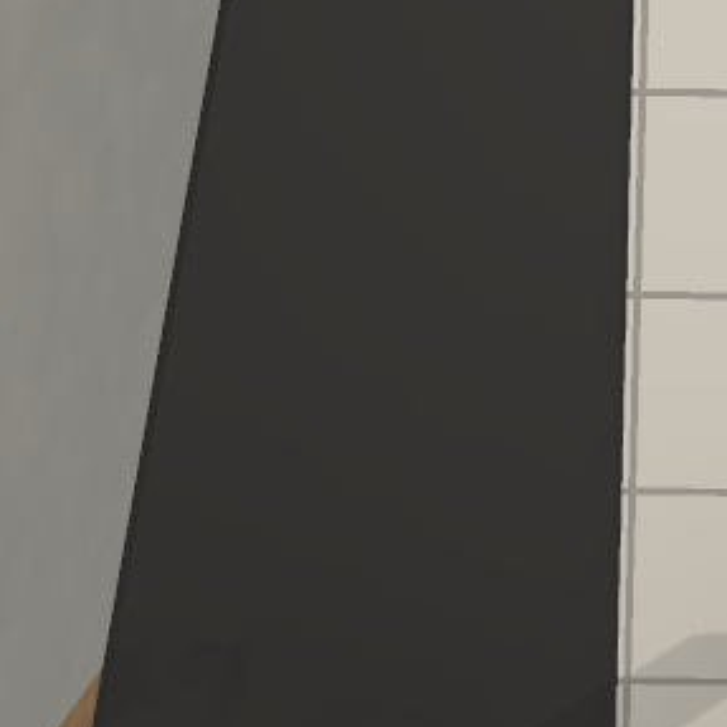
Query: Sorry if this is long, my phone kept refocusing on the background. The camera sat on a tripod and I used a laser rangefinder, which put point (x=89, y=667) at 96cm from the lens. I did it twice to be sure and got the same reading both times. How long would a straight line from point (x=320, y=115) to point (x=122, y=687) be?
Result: 11cm.
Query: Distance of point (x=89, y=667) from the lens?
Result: 96cm.
